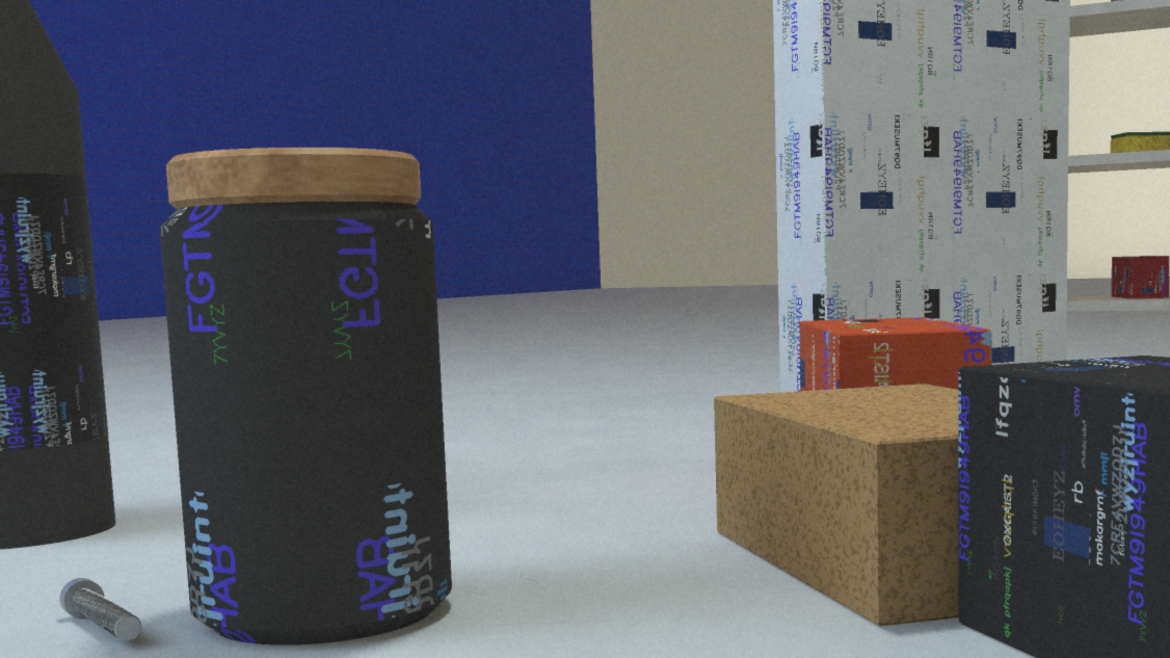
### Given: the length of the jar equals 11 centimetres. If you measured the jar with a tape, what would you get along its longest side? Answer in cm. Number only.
11

